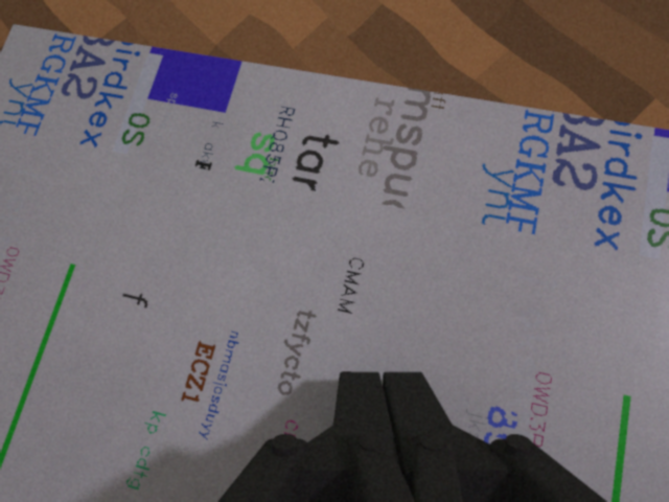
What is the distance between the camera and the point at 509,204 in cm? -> 14.3 cm
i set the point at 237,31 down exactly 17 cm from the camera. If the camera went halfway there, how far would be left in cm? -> 8.5 cm
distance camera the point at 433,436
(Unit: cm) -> 9.5 cm
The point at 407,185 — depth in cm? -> 15.1 cm
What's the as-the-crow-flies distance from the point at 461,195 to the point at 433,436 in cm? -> 7.5 cm
